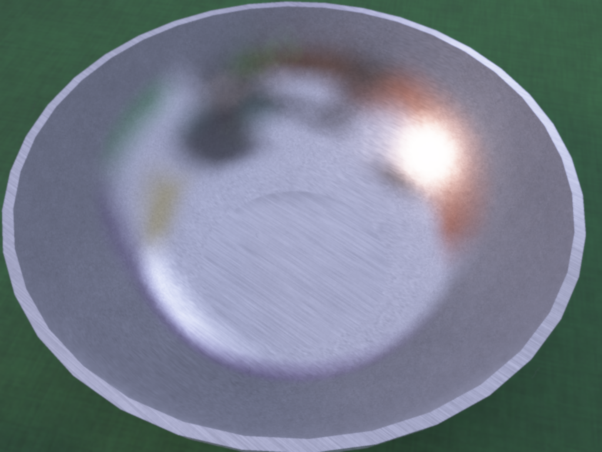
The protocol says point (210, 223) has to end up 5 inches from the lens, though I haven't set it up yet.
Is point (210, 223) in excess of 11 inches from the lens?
No.
